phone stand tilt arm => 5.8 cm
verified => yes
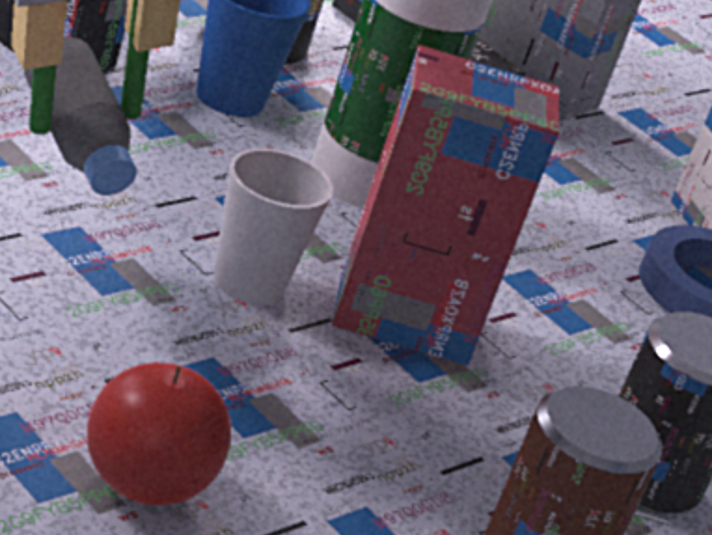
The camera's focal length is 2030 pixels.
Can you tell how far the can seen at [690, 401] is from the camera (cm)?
123.6 centimeters
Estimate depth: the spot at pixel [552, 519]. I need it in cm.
114.7 centimeters
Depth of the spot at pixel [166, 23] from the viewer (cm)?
121.3 centimeters
